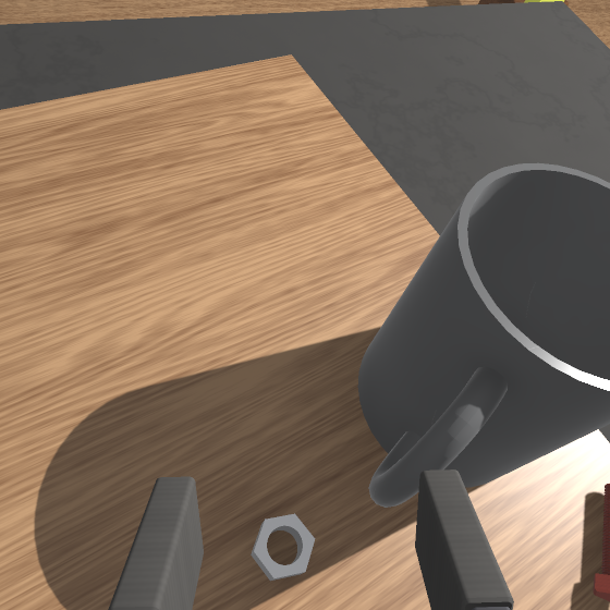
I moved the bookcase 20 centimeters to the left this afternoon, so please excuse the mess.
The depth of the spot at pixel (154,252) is 25 centimeters.
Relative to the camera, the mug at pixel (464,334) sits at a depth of 15 centimeters.
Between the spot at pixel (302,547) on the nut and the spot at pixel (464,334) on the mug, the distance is 10 centimeters.
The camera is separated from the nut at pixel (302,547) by 19 centimeters.
